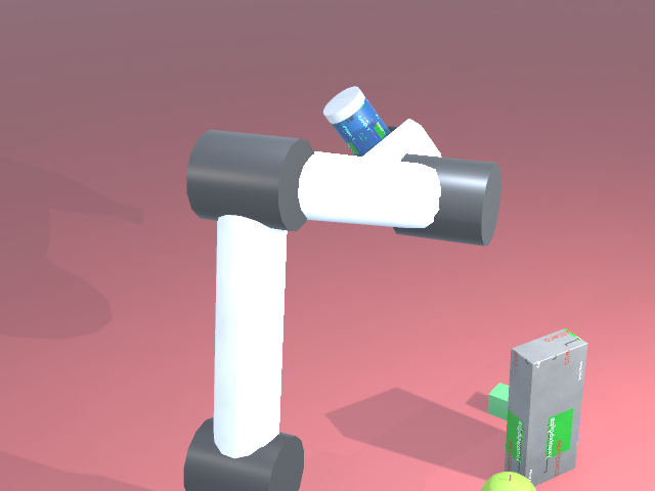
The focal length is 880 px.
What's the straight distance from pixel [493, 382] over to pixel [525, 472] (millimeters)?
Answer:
Straight line: 239 mm.
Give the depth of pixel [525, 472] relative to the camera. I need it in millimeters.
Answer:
Maybe 1101 mm.
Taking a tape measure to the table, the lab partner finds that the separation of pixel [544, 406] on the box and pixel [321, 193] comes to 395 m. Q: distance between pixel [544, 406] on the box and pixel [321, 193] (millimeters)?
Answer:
395 m can't be right. It looks like about 395 mm.
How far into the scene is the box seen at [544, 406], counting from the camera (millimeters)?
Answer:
About 1069 mm from the camera.
